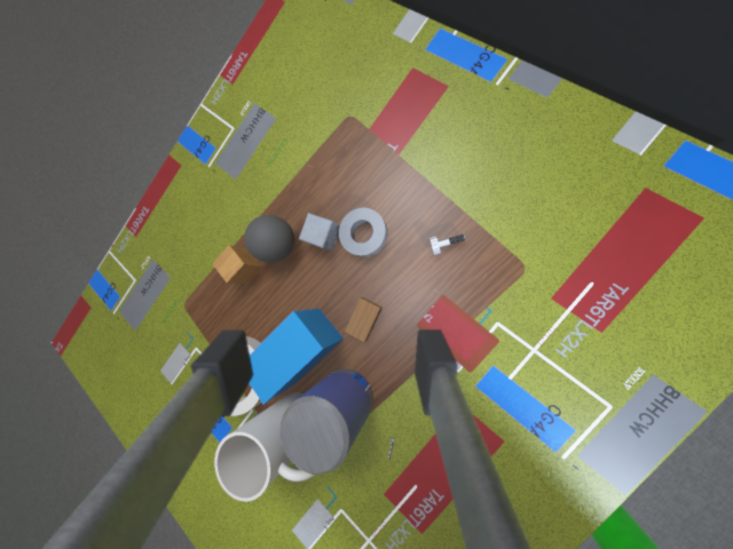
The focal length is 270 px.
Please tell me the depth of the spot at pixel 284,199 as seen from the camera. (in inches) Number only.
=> 16.2
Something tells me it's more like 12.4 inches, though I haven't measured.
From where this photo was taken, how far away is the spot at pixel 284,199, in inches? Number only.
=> 16.2
